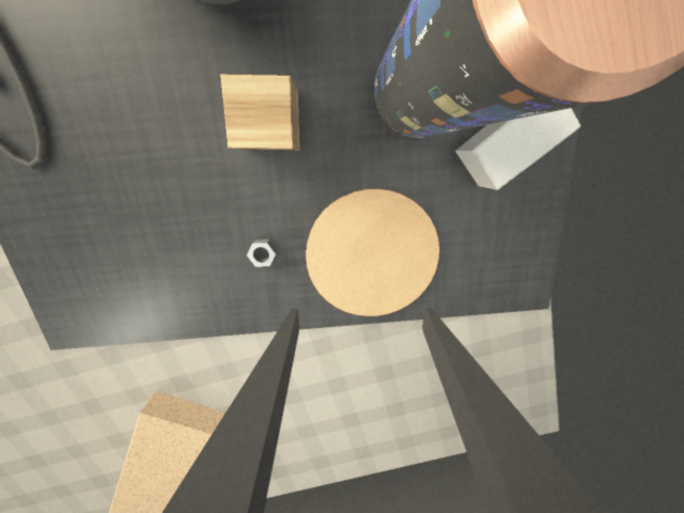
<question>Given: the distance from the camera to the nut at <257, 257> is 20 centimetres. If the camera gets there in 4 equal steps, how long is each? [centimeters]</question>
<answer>5</answer>
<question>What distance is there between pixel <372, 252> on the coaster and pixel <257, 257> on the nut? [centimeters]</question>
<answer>8</answer>
